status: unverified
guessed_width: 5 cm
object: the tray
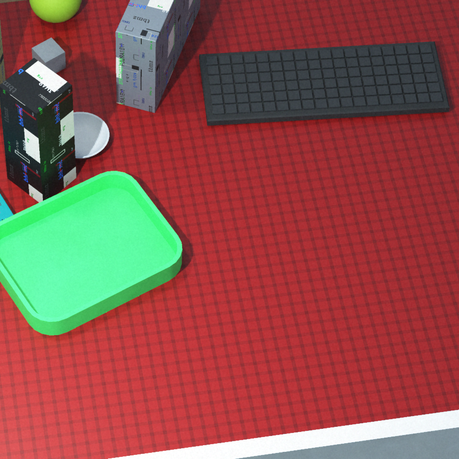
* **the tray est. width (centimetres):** 24
